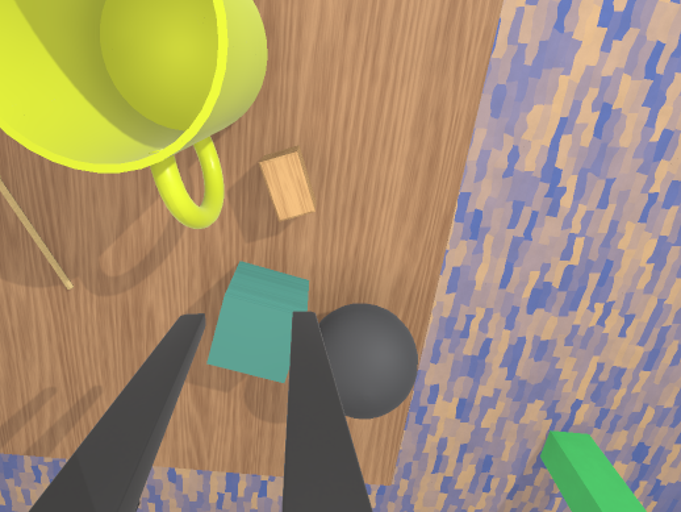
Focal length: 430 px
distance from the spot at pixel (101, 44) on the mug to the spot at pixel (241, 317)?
161 millimetres
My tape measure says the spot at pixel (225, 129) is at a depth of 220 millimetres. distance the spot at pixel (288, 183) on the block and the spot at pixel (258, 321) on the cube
72 millimetres
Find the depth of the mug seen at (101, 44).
198 millimetres
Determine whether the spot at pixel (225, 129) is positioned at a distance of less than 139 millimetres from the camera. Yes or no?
no
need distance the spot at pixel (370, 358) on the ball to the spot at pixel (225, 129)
139 millimetres
